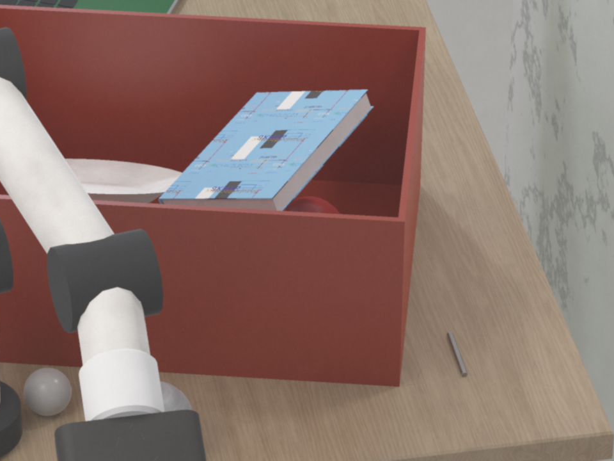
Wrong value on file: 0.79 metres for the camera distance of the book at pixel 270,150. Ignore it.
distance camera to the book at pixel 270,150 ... 2.78 metres
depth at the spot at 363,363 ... 2.75 metres
